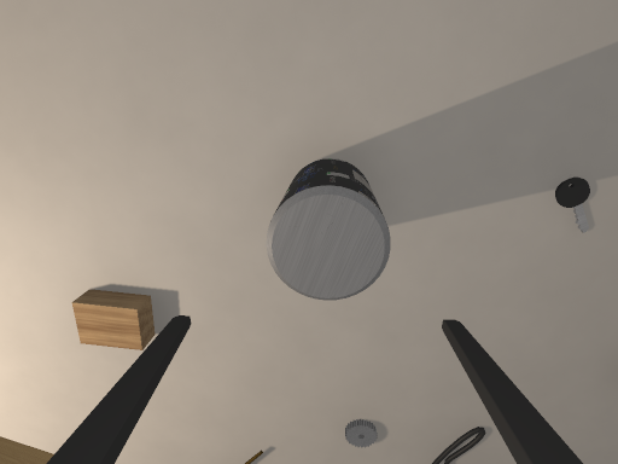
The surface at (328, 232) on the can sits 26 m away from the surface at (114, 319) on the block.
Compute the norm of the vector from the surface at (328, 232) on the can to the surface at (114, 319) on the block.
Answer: About 26.1 cm, going by the photo. Is 26 m a typo?
